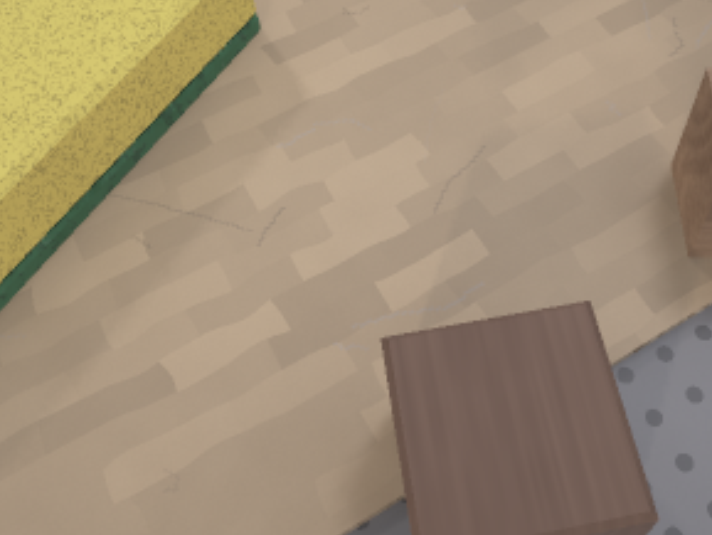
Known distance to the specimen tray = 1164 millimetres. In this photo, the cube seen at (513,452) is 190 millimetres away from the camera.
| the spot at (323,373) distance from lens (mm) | 260 |
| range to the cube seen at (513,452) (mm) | 190 |
